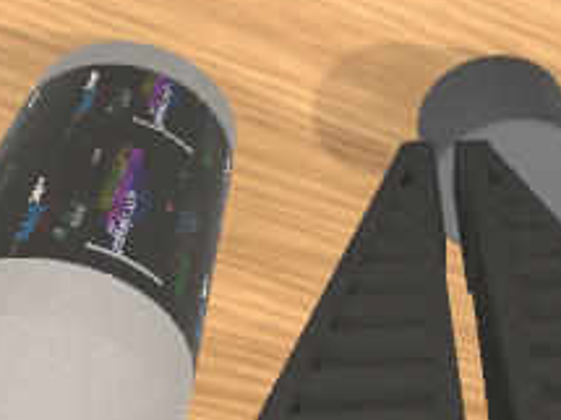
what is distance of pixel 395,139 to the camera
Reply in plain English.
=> Pixel 395,139 has a depth from the camera of 293mm.
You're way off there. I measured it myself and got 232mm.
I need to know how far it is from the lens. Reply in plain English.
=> In camera coordinates, pixel 395,139 has a depth of 232mm.
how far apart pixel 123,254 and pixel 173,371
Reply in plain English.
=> The segment joining pixel 123,254 and pixel 173,371 has a length of 22mm.
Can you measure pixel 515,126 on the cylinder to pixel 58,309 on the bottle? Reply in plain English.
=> The Euclidean distance from pixel 515,126 on the cylinder to pixel 58,309 on the bottle measures 102mm.
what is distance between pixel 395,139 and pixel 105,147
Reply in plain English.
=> From pixel 395,139 to pixel 105,147 it is 82mm.
